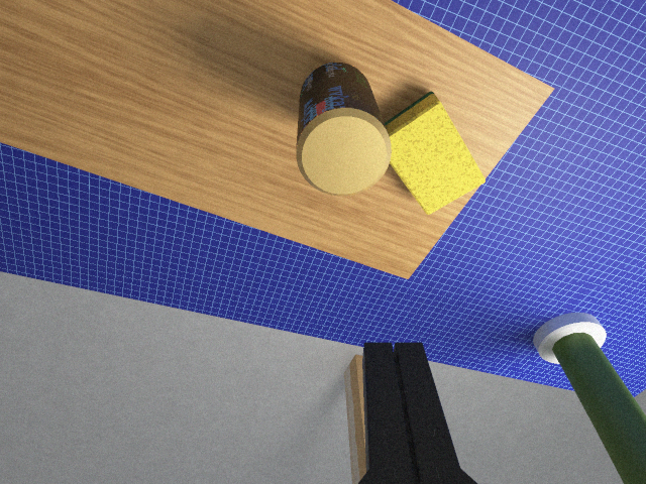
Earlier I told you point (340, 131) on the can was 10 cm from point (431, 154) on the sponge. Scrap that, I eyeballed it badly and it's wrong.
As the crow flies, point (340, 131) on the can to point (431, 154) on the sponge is 14.4 cm.
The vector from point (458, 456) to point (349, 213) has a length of 246.1 cm.
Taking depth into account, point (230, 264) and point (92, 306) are 136 cm apart.
